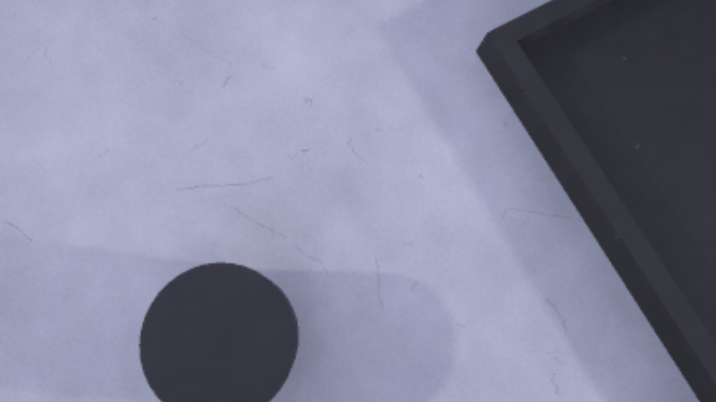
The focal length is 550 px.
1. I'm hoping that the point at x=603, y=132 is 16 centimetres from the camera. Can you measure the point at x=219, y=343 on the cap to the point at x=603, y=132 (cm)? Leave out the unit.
13.5
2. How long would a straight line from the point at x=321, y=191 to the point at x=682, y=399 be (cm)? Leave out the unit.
12.4
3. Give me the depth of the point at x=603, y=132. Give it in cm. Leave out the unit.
18
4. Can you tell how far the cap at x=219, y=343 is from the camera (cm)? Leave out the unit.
13.8
